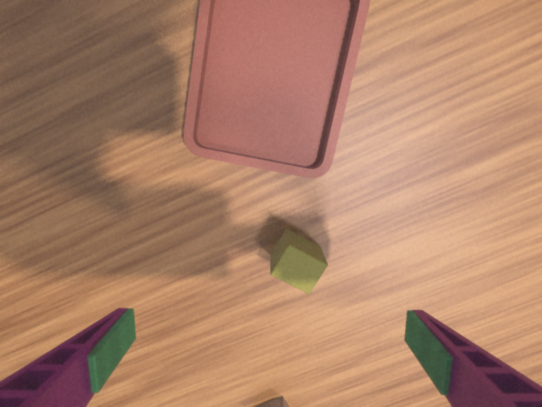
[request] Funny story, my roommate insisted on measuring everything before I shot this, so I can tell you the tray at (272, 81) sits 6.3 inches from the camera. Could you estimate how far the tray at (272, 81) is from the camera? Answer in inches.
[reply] 6.3
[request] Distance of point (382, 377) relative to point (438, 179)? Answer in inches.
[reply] 5
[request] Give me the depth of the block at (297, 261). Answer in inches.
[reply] 6.2
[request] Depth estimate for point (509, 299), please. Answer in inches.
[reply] 7.5
